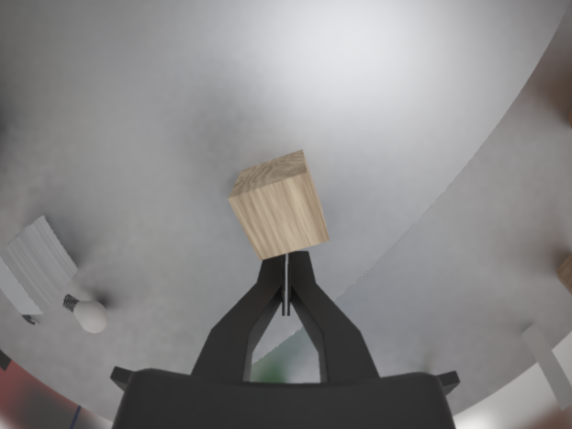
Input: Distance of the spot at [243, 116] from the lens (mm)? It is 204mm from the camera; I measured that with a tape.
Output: 204mm
